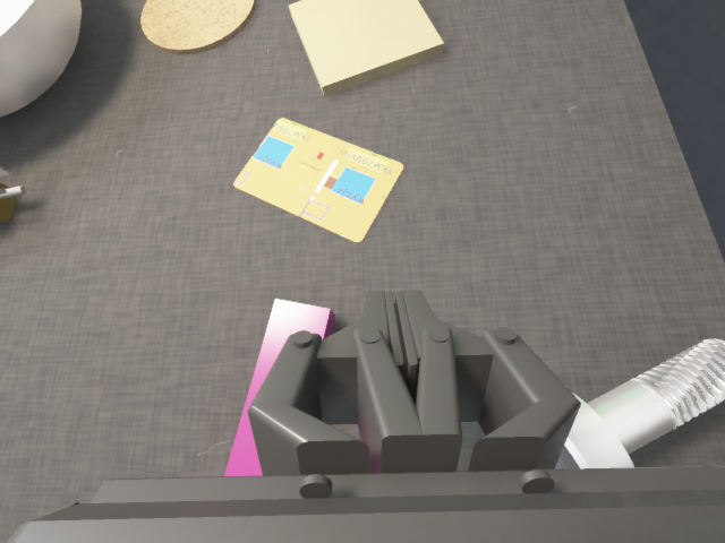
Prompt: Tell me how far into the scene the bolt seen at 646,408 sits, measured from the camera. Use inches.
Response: About 4.9 inches

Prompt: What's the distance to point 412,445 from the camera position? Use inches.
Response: About 2.3 inches

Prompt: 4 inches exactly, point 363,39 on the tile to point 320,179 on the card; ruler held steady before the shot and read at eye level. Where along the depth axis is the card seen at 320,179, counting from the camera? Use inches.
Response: About 8 inches

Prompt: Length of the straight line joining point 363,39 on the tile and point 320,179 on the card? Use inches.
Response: 4 inches

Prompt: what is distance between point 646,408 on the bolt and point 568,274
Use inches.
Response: About 2.6 inches

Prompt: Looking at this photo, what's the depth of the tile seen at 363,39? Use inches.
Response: About 8.9 inches

